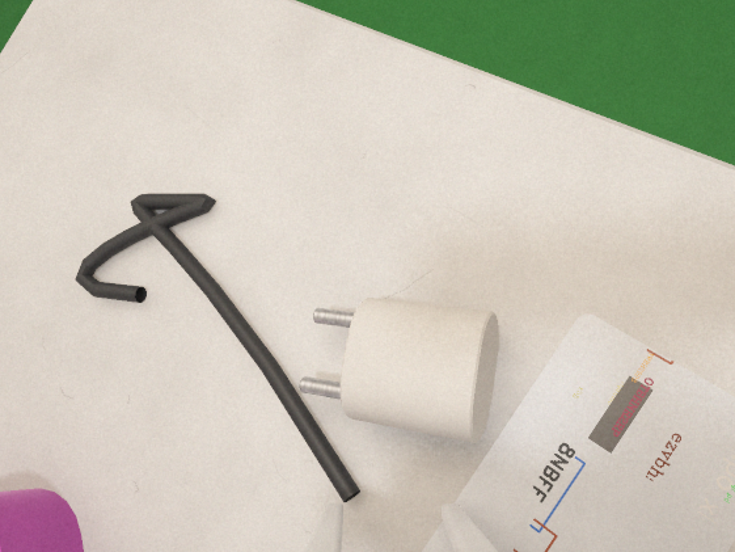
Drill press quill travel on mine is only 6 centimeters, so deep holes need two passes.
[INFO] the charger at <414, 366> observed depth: 14.7 centimeters
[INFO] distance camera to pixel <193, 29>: 23.2 centimeters
